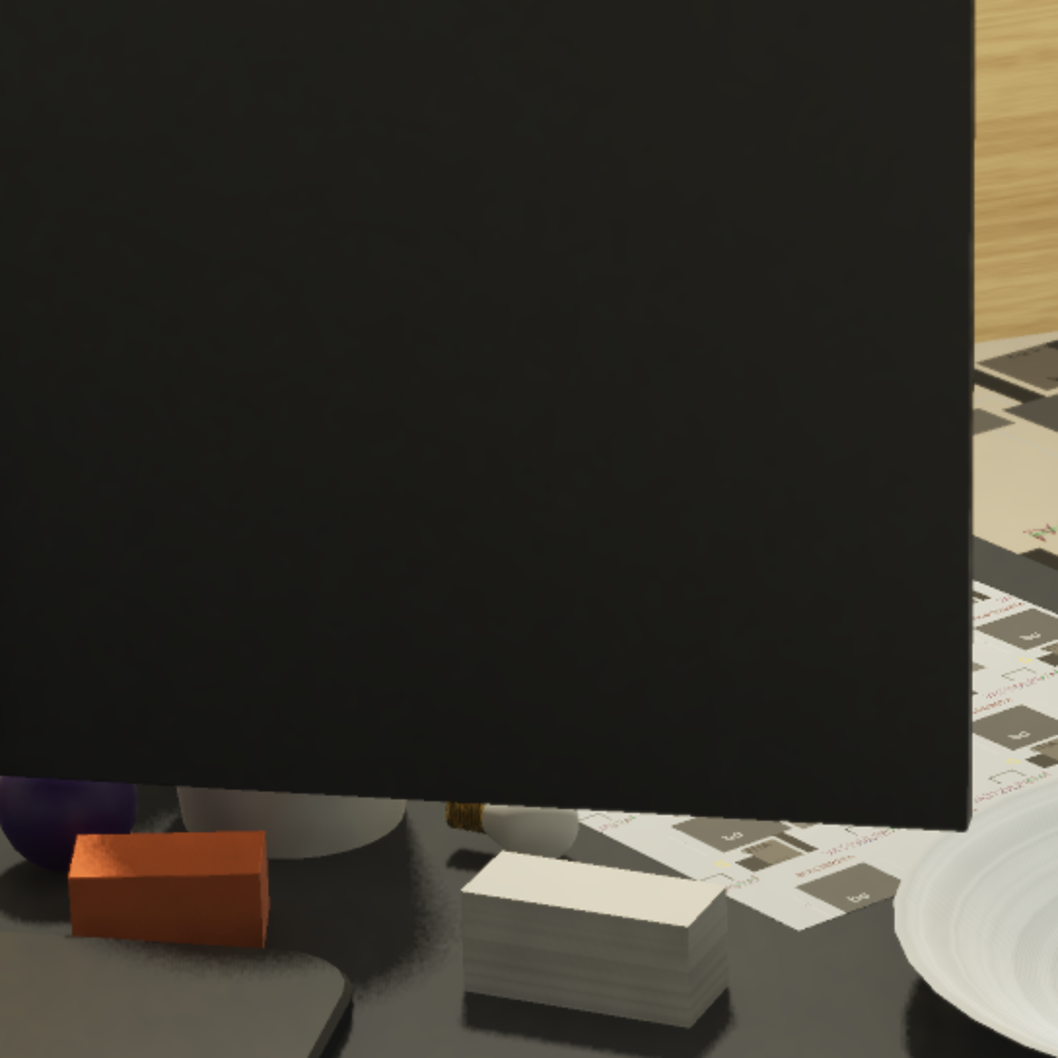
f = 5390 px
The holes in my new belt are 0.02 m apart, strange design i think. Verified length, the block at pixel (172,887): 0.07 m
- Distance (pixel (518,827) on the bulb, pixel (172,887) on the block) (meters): 0.14
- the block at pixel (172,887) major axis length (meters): 0.07
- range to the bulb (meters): 1.96
